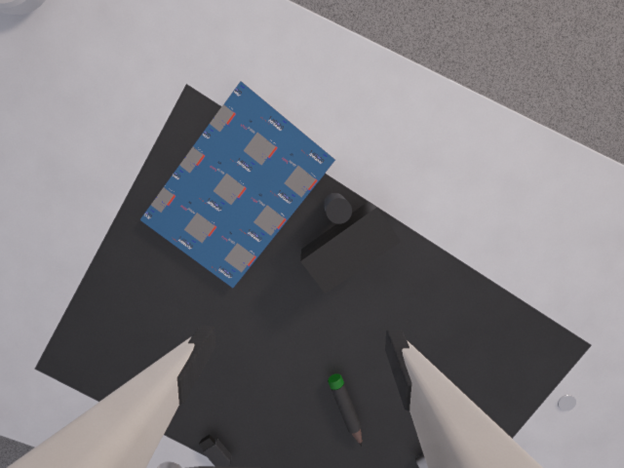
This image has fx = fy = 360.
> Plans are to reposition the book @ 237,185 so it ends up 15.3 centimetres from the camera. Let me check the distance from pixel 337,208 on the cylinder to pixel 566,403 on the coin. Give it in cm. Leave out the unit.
41.8
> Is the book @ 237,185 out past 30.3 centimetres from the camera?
yes
